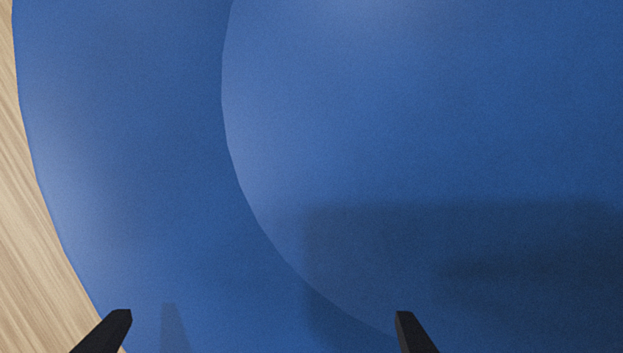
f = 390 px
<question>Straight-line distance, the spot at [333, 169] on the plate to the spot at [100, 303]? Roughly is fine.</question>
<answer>about 0.07 m</answer>
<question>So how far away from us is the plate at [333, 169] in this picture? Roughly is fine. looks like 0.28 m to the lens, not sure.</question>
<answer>about 0.1 m</answer>
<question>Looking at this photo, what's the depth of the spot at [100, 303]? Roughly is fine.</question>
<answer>about 0.11 m</answer>
